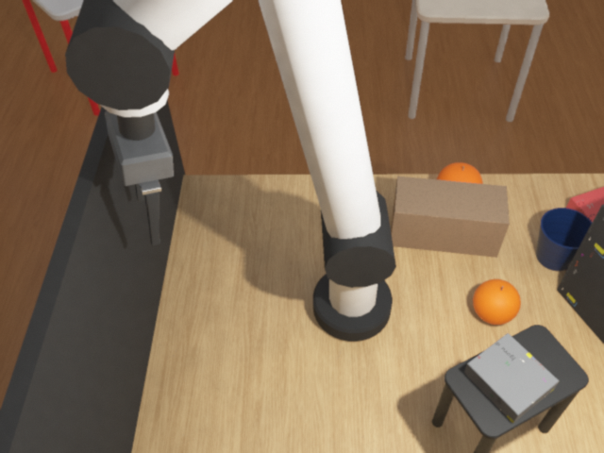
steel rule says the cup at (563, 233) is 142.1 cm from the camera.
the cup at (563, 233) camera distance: 142.1 cm
